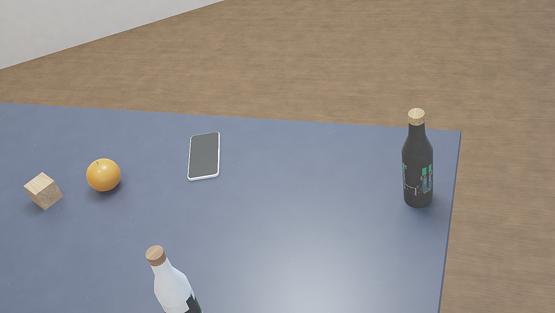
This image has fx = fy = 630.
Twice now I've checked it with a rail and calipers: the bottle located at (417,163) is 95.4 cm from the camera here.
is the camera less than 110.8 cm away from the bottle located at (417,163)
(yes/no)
Yes
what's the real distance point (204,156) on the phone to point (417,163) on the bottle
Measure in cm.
43
